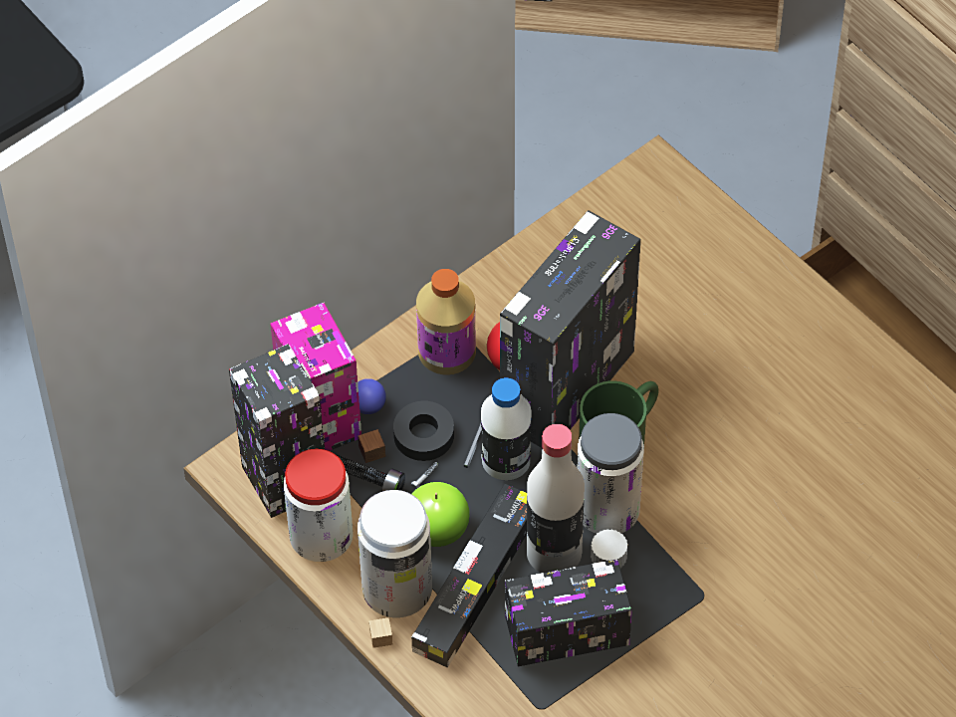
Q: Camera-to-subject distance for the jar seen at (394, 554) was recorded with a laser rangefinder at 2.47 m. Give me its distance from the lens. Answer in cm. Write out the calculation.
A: Depth = 247.0 cm (as stated)
There's nothing to calculate: the depth is 247.0 cm.
